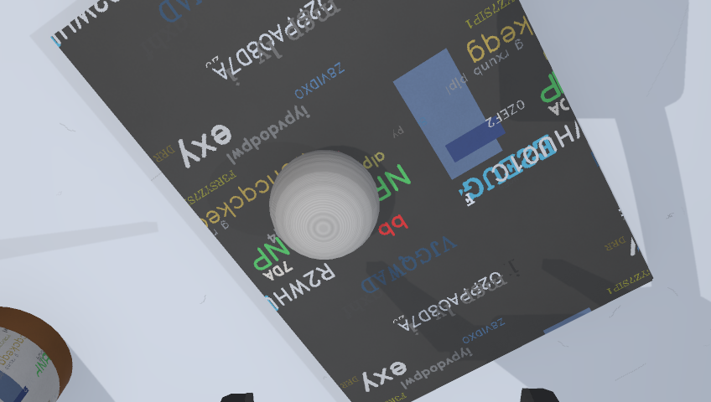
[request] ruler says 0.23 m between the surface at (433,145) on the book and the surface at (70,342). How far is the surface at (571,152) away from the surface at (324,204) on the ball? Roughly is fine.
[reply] 0.12 m.
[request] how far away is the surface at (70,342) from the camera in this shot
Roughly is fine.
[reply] 0.32 m.
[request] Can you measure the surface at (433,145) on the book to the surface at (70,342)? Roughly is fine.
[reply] 0.23 m.
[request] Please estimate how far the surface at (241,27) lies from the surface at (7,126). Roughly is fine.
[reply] 0.13 m.
